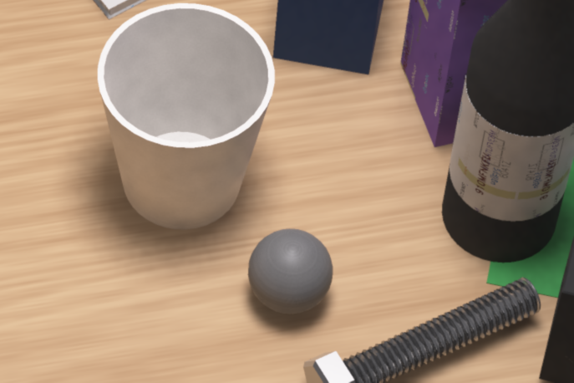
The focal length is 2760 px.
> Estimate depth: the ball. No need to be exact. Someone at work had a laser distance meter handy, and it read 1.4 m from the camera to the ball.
1.4 m
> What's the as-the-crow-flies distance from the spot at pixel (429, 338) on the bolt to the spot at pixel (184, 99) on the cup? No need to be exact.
around 0.2 m
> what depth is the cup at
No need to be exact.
around 1.5 m
